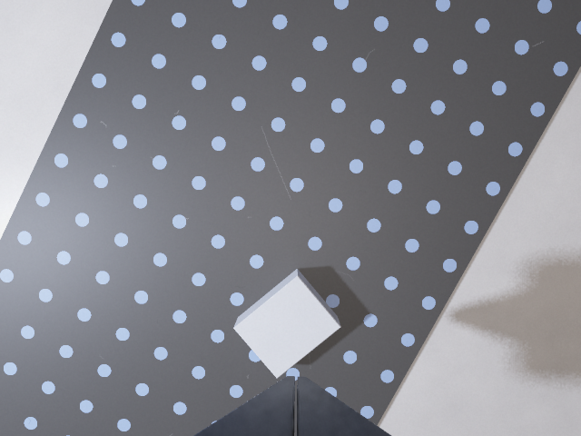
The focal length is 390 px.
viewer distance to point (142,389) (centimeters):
22.4
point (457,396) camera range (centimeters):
22.7
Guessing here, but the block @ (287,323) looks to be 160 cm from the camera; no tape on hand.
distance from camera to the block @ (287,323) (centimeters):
20.3
